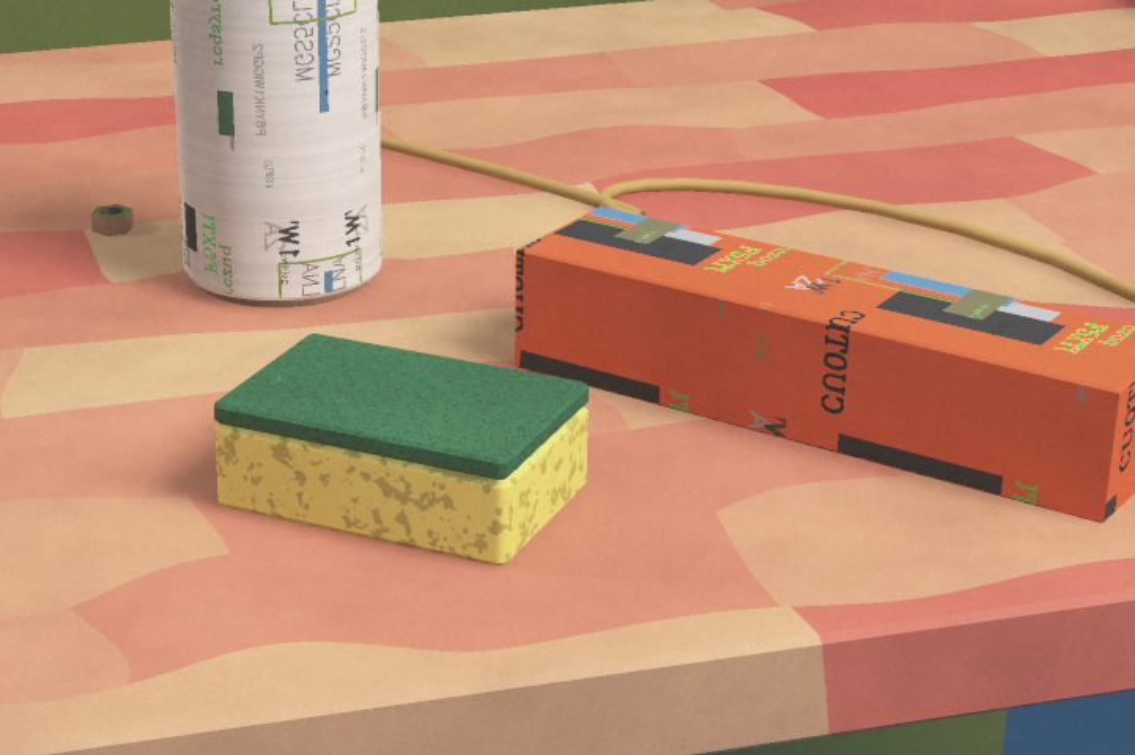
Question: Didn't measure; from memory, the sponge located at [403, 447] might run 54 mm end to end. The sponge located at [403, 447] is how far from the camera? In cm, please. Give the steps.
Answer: True size ~ 10.2 cm
Edge pixels: (214, 414), (586, 482)
Apparent size = sqrt((586 - 214)**2 + (482 - 414)**2) = 378 px
Focal length ~ 2490 px
Depth = focal length * true size / apparent size = 2490 * 10.2 / 378 = 67.2 cm
